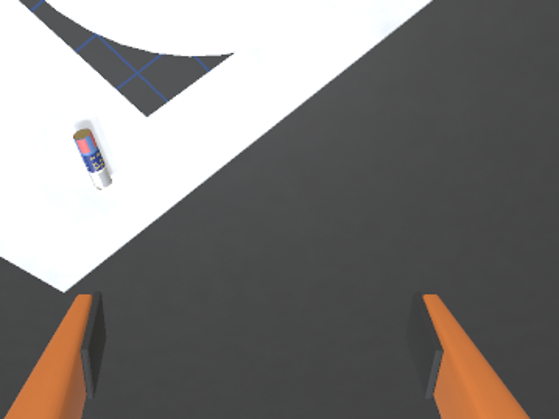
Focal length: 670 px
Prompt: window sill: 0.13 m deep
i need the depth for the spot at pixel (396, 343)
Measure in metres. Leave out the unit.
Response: 1.891

